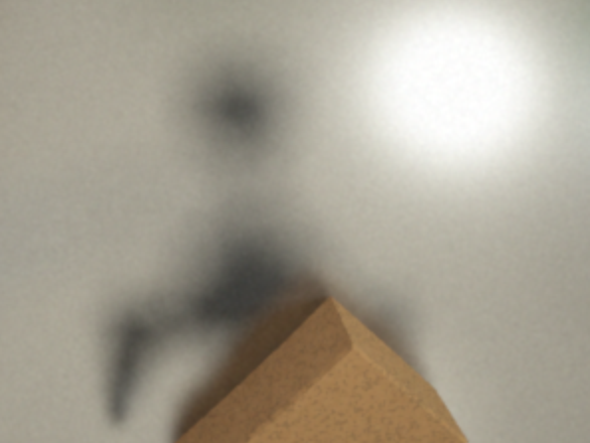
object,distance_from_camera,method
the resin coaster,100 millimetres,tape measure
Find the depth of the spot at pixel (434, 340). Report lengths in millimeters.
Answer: 135
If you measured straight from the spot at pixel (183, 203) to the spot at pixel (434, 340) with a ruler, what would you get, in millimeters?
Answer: 82
